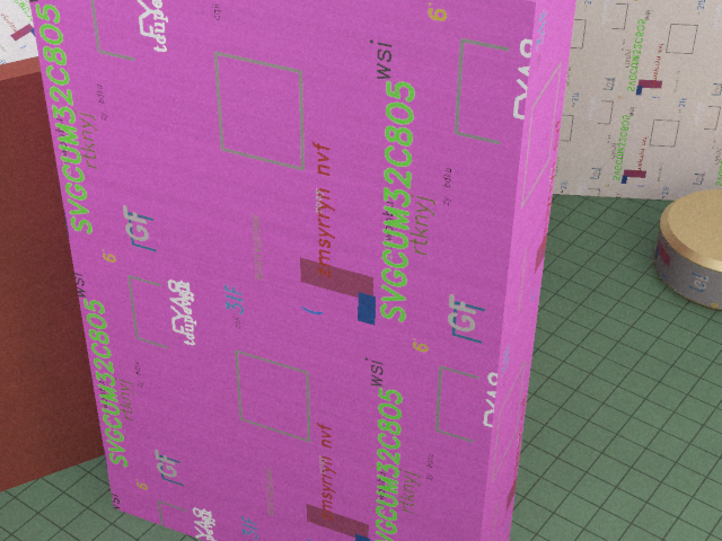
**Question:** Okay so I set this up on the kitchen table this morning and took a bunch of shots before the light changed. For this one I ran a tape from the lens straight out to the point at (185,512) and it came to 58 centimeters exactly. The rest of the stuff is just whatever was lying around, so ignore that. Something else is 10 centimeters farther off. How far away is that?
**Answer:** 68 centimeters

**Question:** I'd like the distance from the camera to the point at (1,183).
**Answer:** Around 52 centimeters

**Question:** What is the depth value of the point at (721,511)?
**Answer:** Around 61 centimeters

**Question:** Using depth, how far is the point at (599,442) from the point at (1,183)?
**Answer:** Around 32 centimeters

